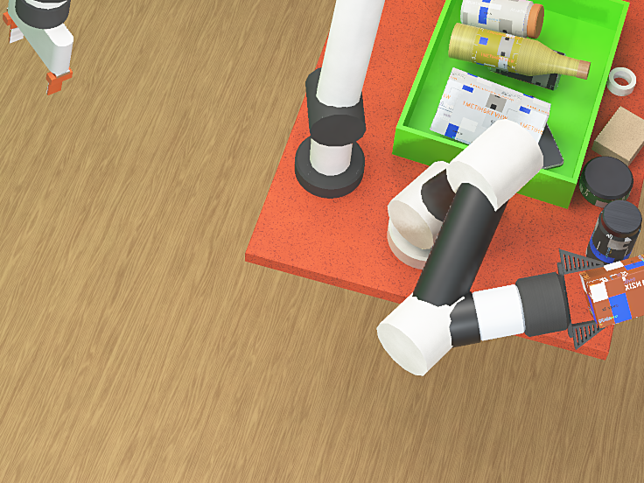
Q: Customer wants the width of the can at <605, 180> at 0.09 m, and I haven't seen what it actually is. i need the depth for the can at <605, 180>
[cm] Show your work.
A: Real size ≈ 8.3 cm
Endpoints: (583, 170), (629, 194)
Size in pixels = √((629 - 583)² + (194 - 170)²) = 52 px
Focal length ≈ 1510 px
Distance from the camera = focal length × real size / size in pixels = 1510 × 8.3 / 52 = 241.0 cm
